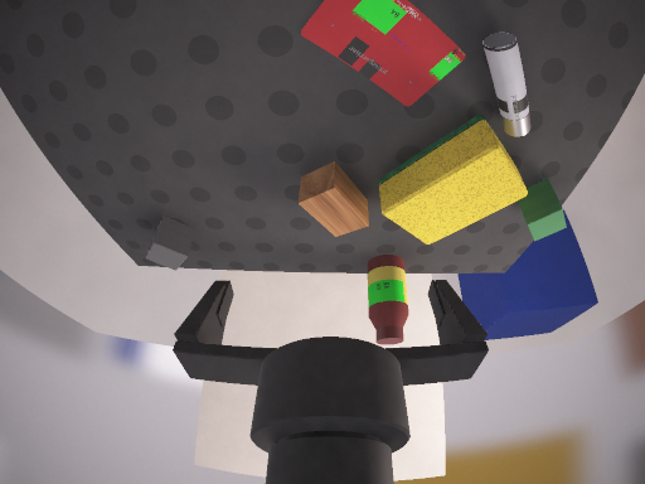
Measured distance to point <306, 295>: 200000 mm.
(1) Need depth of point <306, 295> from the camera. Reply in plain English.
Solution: That 200000 mm doesn't fit this picture. I'd estimate 756 mm.
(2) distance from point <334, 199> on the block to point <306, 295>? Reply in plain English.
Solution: Somewhere around 553 mm.
